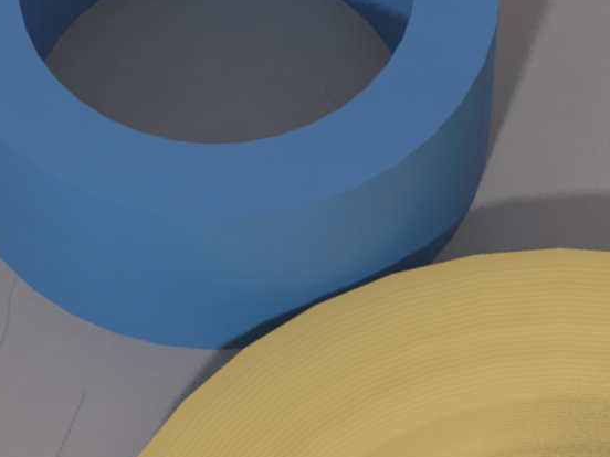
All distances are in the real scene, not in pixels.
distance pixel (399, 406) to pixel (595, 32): 0.103m
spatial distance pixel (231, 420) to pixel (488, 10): 0.092m
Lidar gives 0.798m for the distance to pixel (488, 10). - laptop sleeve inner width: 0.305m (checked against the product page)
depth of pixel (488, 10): 0.798m
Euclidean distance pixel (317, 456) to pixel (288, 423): 0.008m
